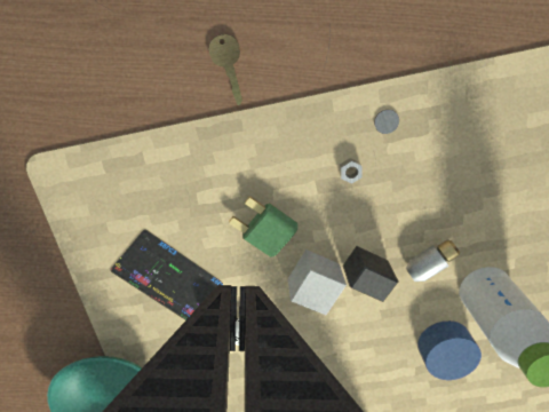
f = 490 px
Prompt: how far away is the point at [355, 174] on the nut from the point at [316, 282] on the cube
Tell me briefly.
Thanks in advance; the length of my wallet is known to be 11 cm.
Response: Around 9.1 cm, point to point.

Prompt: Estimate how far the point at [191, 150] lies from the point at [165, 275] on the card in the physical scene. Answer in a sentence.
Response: I get 11.8 cm.

